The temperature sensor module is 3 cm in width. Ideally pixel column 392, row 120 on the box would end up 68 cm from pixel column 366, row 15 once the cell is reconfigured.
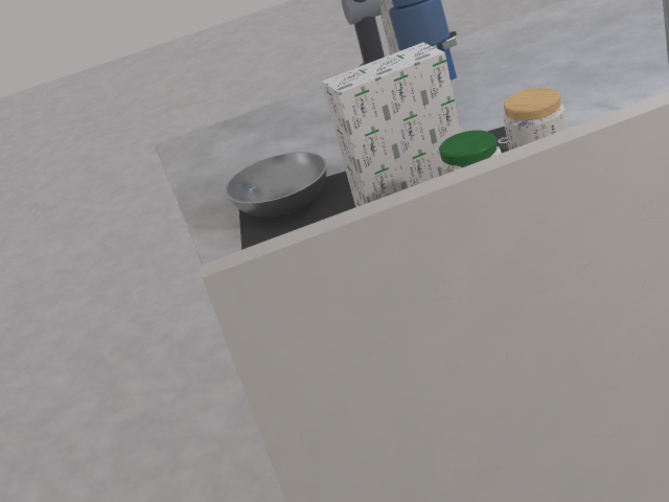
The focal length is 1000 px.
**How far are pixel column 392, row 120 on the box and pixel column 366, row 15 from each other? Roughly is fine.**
approx 55 cm

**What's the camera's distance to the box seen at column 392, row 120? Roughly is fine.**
Its depth is about 130 cm.

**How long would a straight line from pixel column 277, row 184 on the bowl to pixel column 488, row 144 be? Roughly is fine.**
It's about 46 cm.

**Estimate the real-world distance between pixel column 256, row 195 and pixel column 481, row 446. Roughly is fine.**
Estimated: 77 cm.

